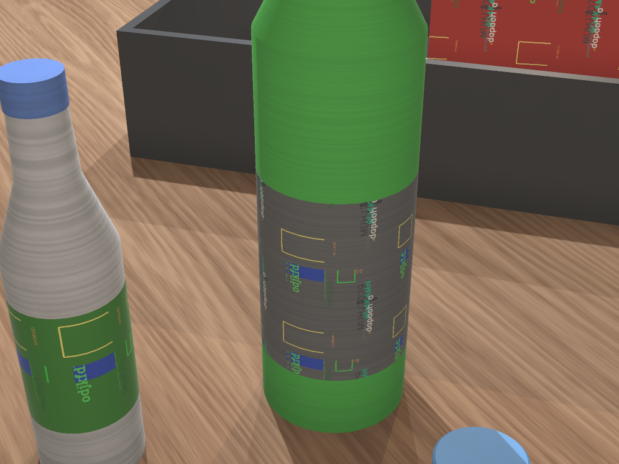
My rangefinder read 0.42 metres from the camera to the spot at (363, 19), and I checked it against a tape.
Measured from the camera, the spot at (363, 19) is 0.42 metres away.
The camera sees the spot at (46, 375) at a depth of 0.464 metres.
